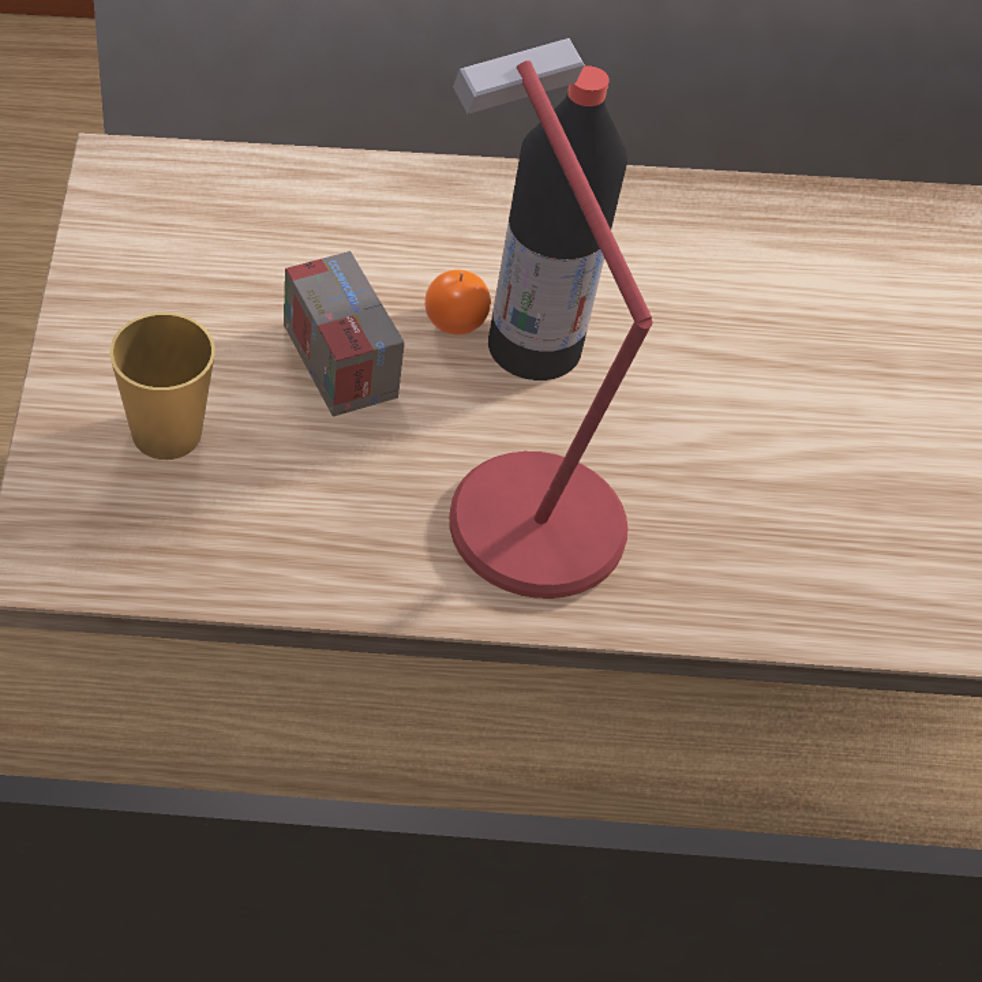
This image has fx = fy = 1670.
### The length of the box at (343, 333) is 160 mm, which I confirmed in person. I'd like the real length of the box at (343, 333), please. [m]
0.16

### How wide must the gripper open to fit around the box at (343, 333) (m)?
0.1

